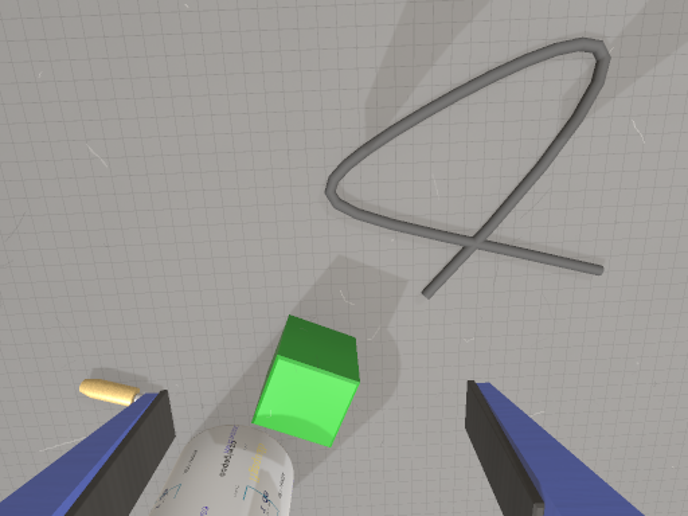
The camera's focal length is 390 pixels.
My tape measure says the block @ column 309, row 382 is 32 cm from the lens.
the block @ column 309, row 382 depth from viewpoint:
32 cm.
